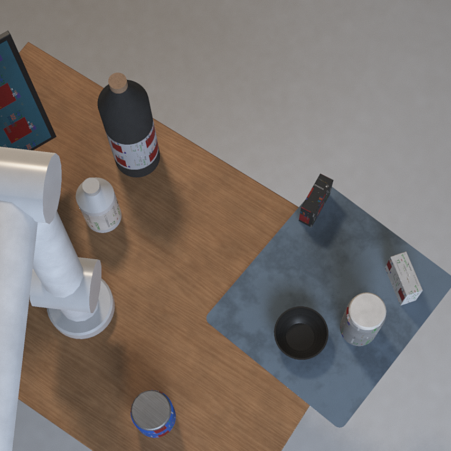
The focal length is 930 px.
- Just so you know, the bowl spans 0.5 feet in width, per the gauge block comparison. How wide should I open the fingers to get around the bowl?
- 0.5 feet
